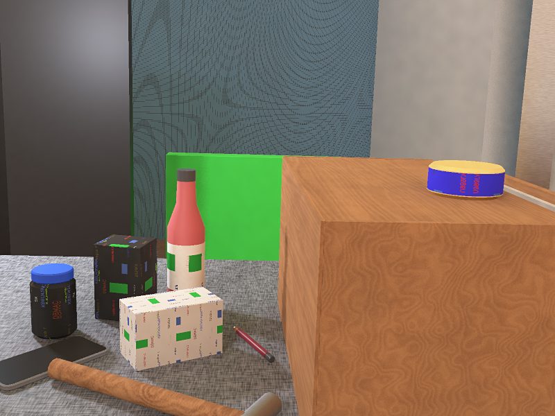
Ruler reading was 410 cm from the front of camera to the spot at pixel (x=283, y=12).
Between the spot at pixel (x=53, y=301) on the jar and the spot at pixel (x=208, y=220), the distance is 189.2 cm.
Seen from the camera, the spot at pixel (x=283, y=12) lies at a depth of 410 cm.
